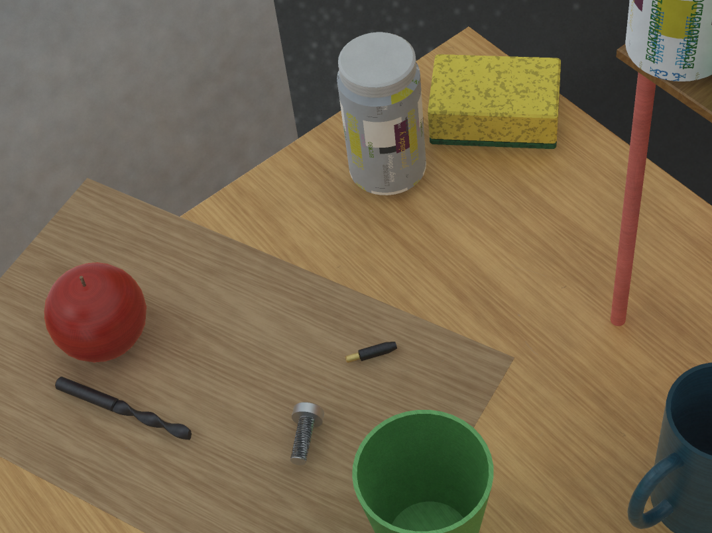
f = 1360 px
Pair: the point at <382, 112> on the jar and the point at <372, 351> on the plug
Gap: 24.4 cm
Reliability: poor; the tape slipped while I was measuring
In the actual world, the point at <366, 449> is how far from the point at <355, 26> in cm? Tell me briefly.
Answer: It comes to 135.9 cm.
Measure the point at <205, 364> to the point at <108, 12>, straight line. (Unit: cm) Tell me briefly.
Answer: Roughly 53.7 cm.
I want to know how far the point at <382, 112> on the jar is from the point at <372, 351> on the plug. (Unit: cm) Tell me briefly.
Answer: About 18.2 cm, straight-line.
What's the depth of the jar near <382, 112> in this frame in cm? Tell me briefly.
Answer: Looks like 103.6 cm.
